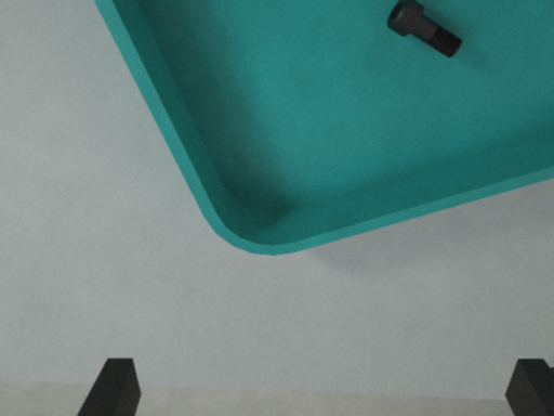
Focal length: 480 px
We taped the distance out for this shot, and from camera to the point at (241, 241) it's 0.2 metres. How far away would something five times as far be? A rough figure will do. That would be 1 metre.
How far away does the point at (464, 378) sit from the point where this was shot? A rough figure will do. The depth is 0.29 metres.
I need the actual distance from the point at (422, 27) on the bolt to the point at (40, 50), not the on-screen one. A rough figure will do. 0.15 metres
